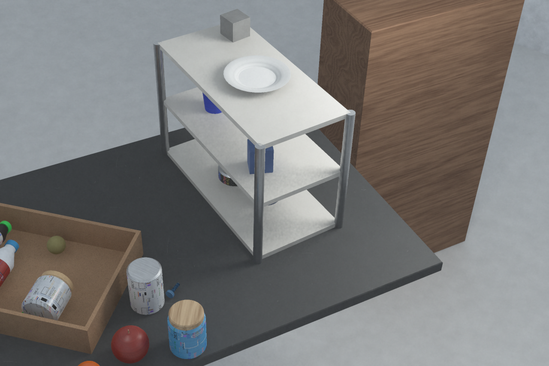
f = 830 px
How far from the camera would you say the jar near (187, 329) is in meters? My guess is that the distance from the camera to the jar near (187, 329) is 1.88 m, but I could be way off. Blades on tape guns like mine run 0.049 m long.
1.66
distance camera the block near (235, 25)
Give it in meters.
1.99
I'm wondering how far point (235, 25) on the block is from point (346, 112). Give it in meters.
0.38
